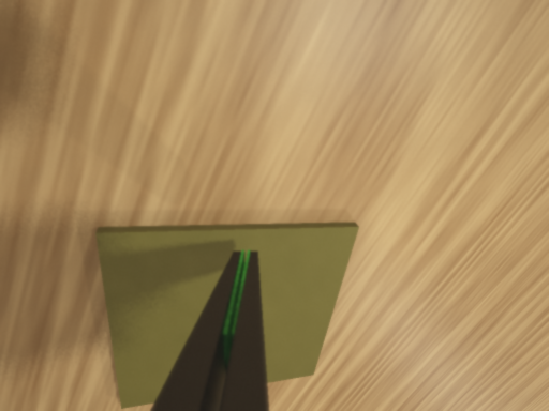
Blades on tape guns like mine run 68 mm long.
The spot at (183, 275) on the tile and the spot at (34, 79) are 71 mm apart.
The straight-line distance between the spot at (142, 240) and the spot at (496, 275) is 182 mm.
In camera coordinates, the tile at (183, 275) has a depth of 111 mm.
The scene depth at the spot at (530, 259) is 172 mm.
